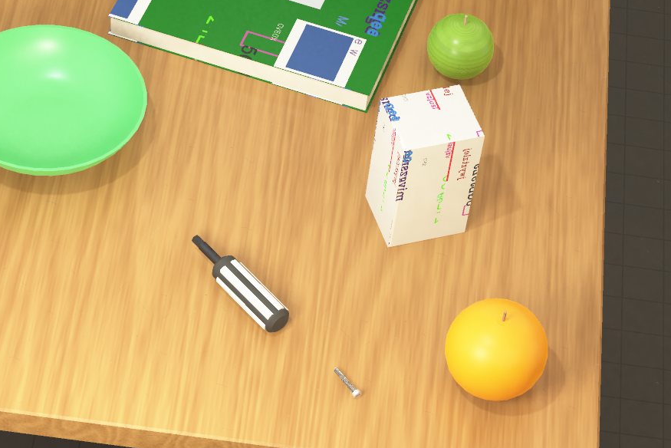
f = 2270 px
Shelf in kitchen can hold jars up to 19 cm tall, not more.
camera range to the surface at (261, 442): 179 cm
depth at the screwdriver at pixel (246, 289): 186 cm
